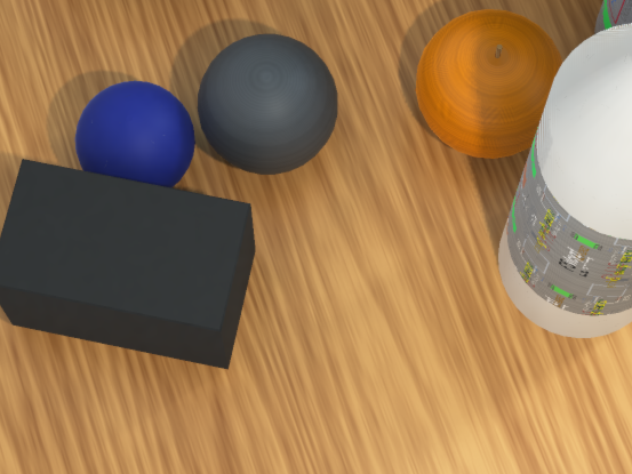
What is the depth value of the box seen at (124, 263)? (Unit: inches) about 30in
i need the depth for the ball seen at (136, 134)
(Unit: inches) about 31in
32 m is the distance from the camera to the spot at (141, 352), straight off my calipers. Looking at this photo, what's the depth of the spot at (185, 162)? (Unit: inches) about 32in
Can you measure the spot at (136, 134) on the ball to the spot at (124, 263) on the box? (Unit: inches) about 3in
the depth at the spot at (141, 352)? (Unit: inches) That 32 m doesn't fit this picture. I'd estimate 32in.
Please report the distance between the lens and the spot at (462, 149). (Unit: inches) about 32in
